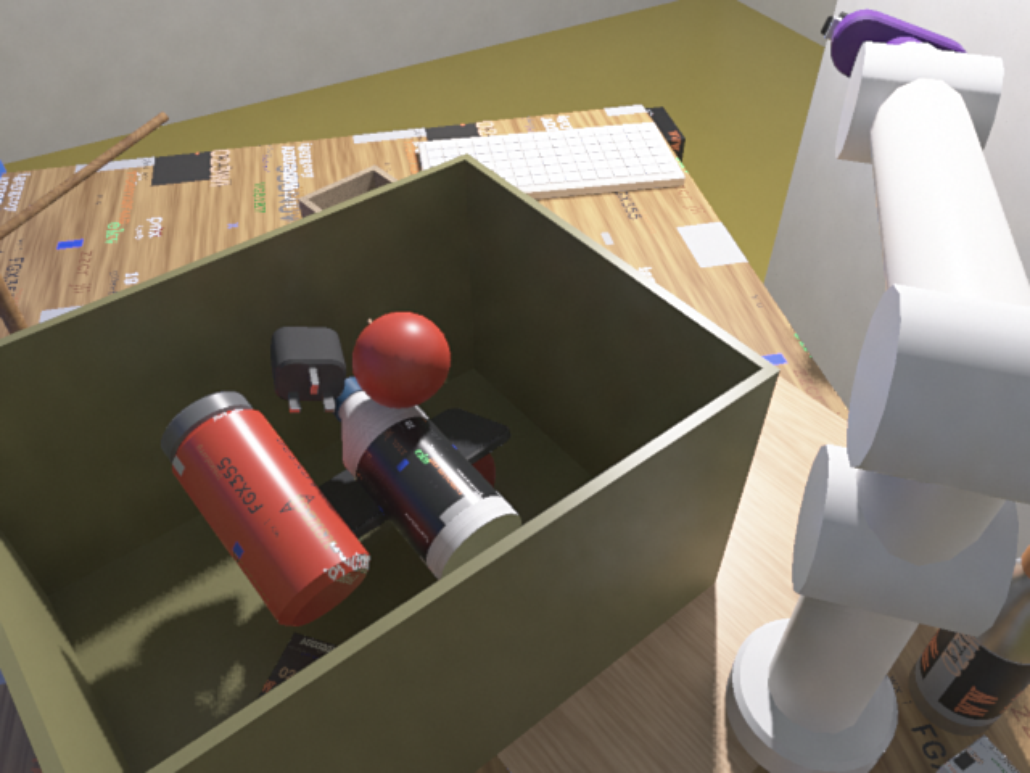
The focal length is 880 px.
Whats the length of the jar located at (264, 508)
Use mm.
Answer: 149
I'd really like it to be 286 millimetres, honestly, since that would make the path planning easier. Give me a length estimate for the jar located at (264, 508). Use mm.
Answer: 149
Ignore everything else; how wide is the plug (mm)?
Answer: 46
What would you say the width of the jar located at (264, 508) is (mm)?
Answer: 61
